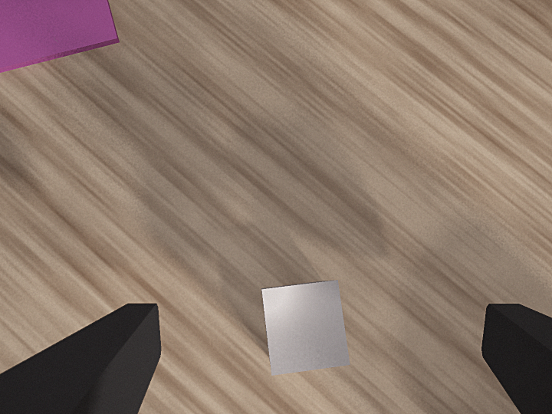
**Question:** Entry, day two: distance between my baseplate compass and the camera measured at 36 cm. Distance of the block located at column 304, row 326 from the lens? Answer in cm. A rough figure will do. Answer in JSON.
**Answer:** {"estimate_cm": 12}

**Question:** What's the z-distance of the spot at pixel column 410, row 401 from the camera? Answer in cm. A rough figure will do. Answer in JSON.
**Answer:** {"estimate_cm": 14}

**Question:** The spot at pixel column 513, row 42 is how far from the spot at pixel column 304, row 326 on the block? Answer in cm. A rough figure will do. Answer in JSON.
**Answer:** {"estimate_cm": 13}

